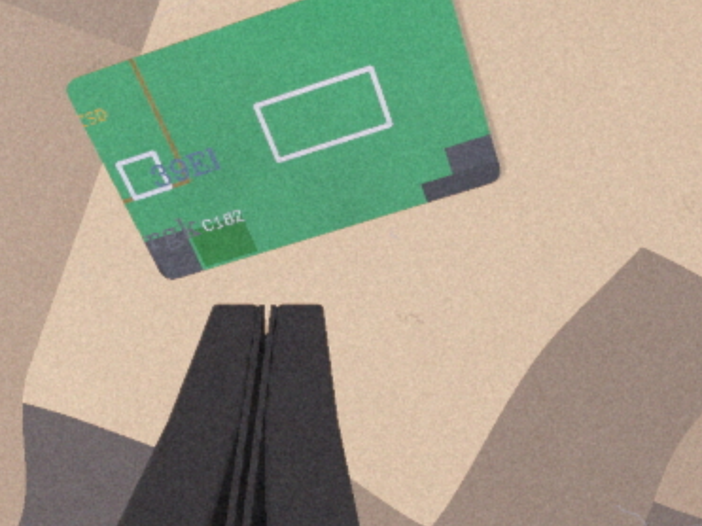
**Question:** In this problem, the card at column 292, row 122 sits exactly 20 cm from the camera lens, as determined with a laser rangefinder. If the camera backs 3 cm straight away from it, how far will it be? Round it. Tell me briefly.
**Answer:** That would be 23 cm.

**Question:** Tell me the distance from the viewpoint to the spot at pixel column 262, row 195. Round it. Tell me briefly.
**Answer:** The camera sees the spot at pixel column 262, row 195 at a depth of 21 cm.

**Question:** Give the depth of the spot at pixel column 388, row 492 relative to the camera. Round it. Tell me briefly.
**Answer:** The distance between the lens and the spot at pixel column 388, row 492 is 26 cm.

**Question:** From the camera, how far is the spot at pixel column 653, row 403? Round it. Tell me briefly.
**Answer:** Measured from the camera, the spot at pixel column 653, row 403 is 24 cm away.

